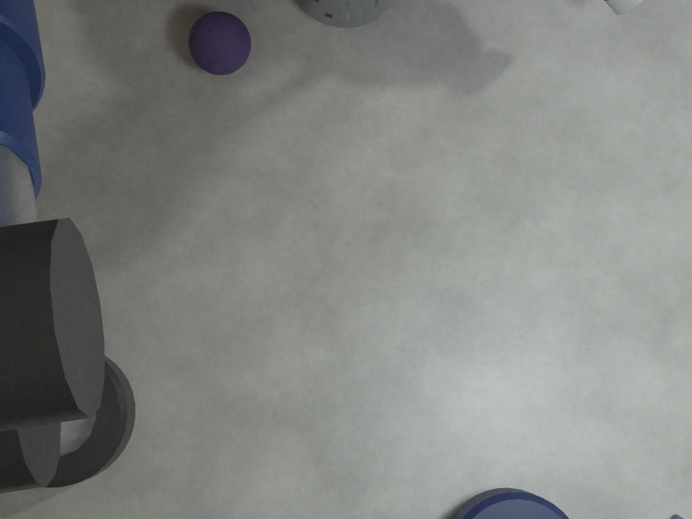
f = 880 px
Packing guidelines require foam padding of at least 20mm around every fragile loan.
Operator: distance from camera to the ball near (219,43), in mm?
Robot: The distance from the camera to the ball near (219,43) is 582mm.
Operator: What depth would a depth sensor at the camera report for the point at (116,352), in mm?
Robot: The scene depth at the point at (116,352) is 588mm.
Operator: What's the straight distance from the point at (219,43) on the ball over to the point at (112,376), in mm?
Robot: Between the point at (219,43) on the ball and the point at (112,376), the distance is 228mm.
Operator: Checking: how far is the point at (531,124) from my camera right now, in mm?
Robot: The depth of the point at (531,124) is 627mm.
